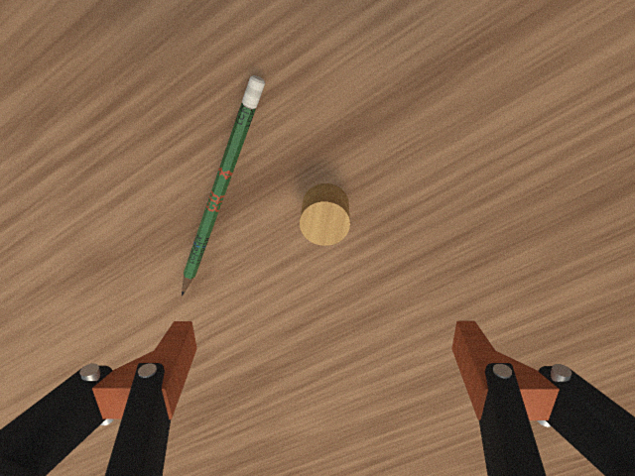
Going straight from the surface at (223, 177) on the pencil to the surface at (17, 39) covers 110 millimeters.
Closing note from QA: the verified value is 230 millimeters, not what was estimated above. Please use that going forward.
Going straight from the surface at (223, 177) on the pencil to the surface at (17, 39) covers 230 millimeters.
